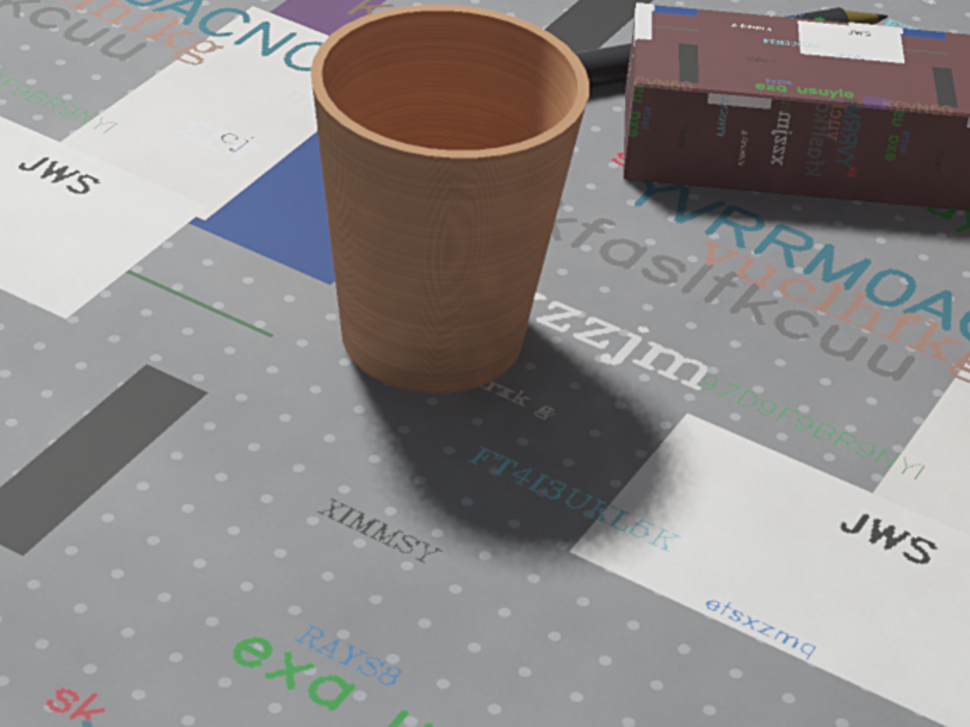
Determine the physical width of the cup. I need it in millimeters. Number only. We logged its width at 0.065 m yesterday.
65
